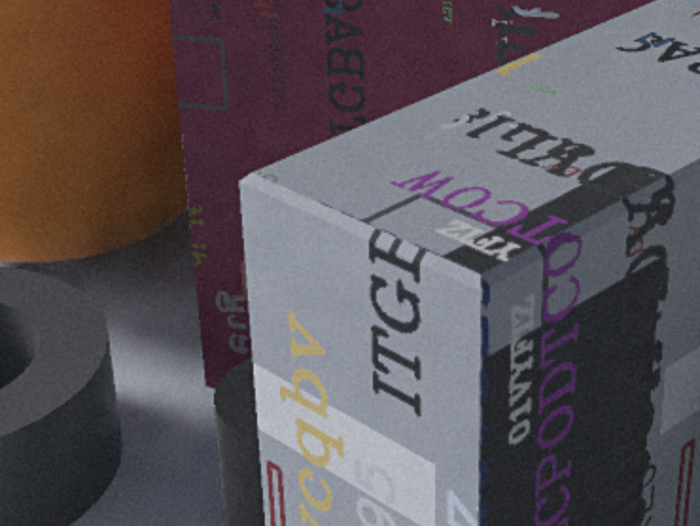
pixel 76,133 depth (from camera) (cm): 24.7
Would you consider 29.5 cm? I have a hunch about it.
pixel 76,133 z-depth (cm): 24.7
